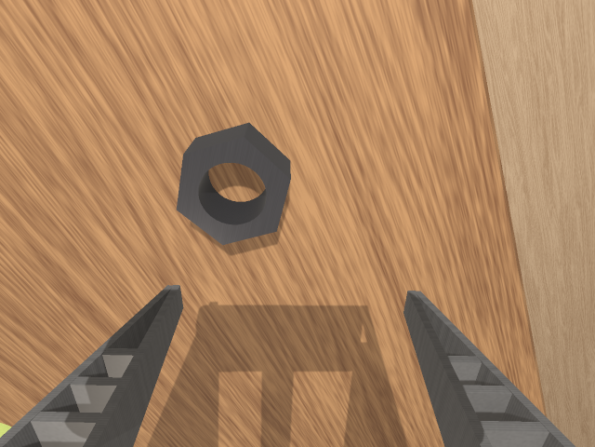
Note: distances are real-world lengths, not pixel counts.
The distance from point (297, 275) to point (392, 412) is 11.8 centimeters.
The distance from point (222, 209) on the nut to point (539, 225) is 122.4 centimeters.
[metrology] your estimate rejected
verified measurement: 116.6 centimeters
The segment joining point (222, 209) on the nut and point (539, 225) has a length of 116.6 centimeters.
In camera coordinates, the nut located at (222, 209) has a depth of 14.8 centimeters.
